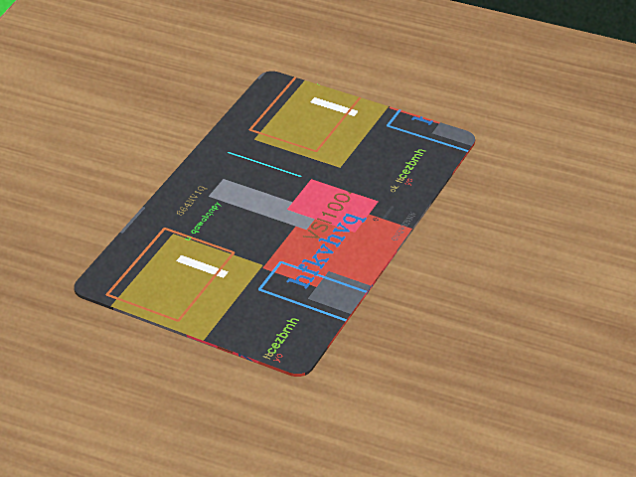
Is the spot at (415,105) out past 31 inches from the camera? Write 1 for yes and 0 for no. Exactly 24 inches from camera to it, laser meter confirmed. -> 0
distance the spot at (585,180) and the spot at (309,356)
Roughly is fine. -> 4 inches.
